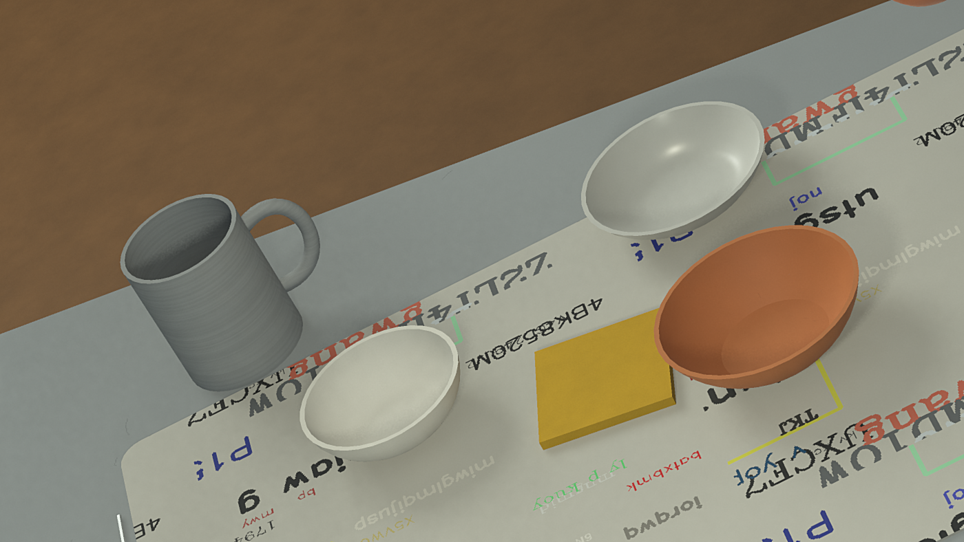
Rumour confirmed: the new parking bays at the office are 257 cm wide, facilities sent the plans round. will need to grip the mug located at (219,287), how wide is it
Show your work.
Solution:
Depth ≈ 218.3 cm
Endpoints: (158, 327), (314, 227)
Apparent span = √((314 - 158)² + (327 - 227)²) = 185 px
Focal length ≈ 3570 px
True span = depth · apparent span / focal length = 218.3 · 185 / 3570 = 11.3 cm
